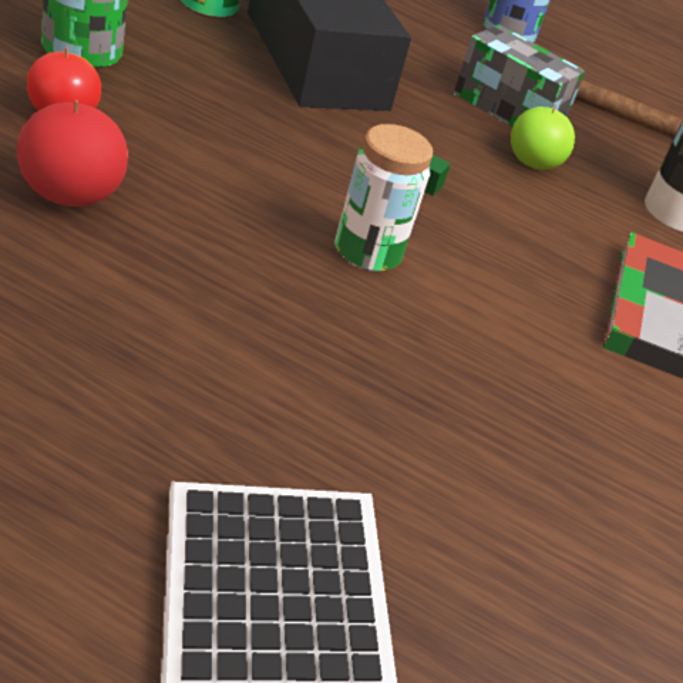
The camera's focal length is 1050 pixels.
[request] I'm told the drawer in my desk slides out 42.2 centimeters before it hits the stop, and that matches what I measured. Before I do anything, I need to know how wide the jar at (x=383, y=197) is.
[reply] Roughly 5.8 centimeters
